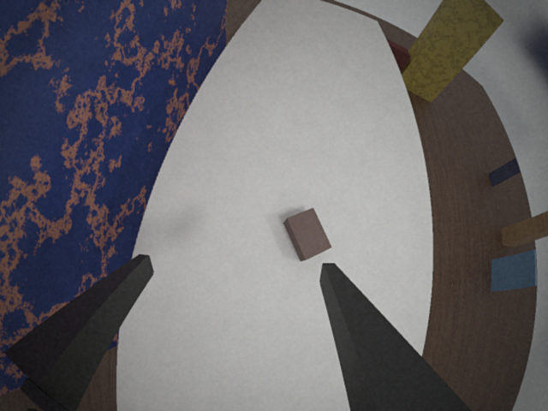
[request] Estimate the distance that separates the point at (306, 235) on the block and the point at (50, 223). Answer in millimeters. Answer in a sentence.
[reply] The vector from the point at (306, 235) on the block to the point at (50, 223) has a length of 516 millimetres.
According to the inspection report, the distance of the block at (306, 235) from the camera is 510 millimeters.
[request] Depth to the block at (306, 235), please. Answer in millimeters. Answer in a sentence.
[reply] The range from the camera to the block at (306, 235) is 510 millimetres.
